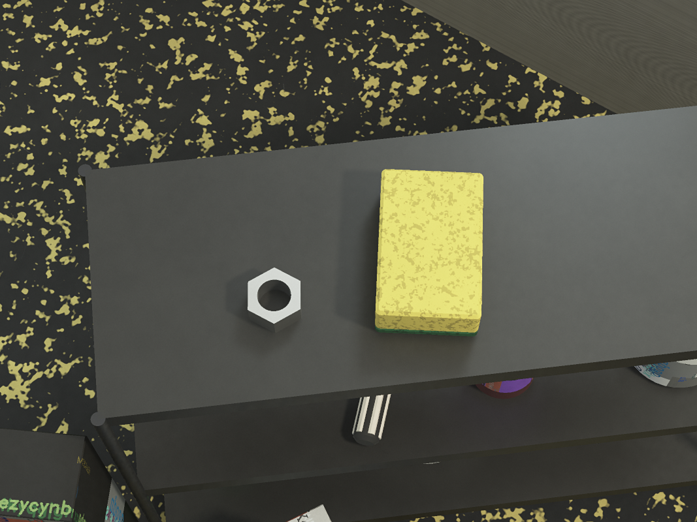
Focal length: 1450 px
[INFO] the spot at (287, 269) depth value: 911 millimeters
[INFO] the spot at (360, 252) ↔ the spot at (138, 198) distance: 147 millimeters
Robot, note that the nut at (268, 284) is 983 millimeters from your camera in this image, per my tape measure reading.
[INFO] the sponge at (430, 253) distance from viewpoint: 965 millimeters
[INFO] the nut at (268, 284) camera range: 983 millimeters
